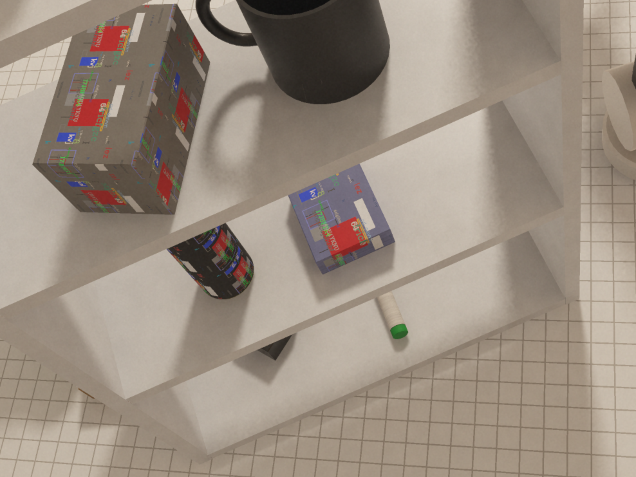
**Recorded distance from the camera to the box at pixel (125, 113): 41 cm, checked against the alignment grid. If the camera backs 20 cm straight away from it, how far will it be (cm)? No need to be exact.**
61 cm

